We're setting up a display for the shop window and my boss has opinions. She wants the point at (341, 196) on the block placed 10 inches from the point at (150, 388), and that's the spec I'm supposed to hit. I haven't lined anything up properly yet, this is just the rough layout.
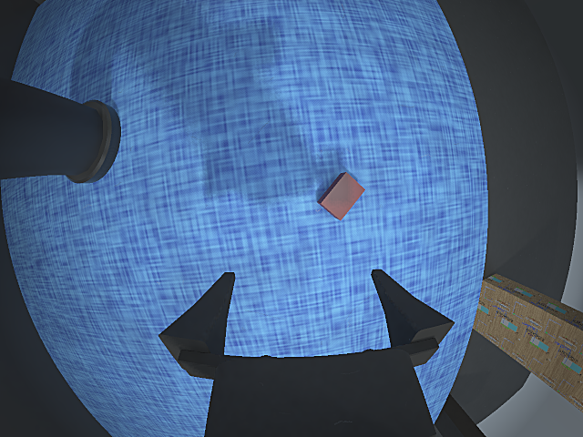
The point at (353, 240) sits 8 inches from the camera.
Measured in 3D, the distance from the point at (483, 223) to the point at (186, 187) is 14 inches.
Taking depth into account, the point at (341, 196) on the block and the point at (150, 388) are 14 inches apart.
